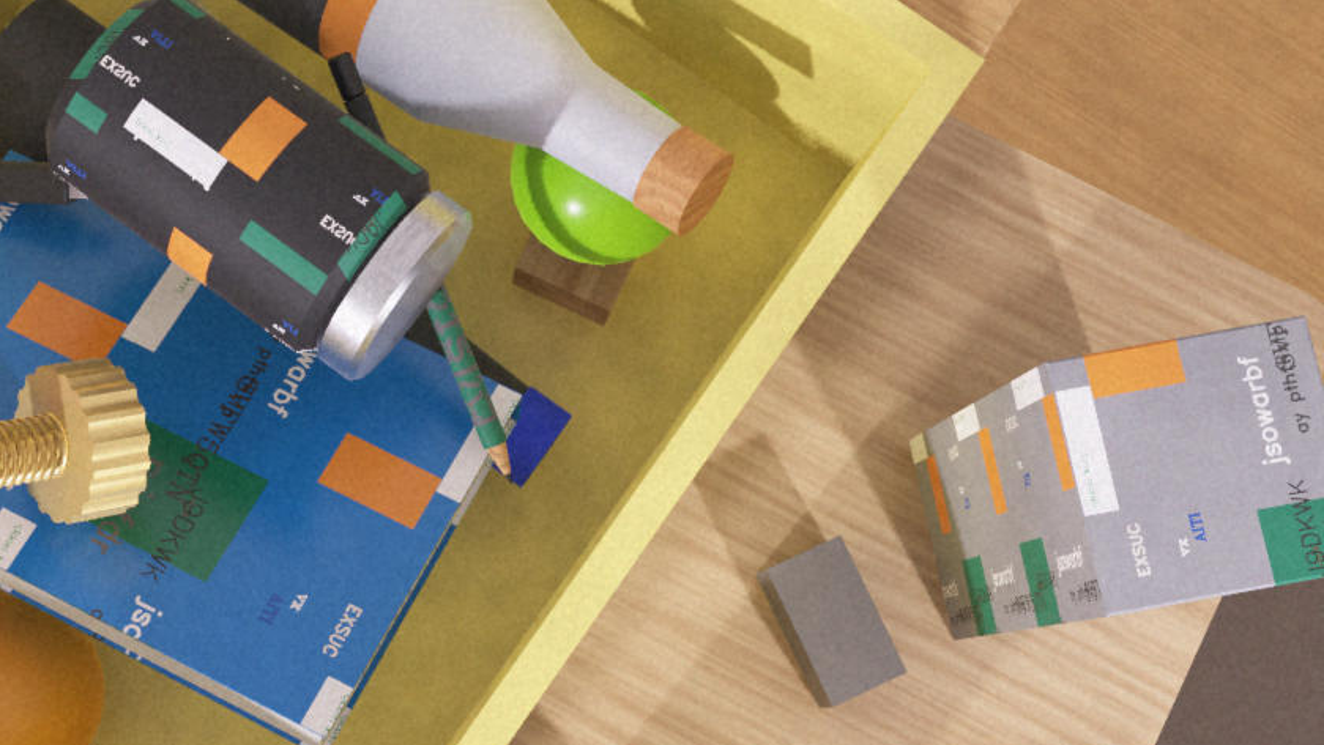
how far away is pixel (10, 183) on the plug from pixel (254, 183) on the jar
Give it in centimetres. 12.8 cm
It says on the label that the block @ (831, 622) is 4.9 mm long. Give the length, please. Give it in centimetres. That 4.9 mm doesn't fit this picture. I'd estimate 4.9 cm.
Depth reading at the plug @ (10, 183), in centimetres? 88.8 cm
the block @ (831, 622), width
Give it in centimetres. 3.1 cm
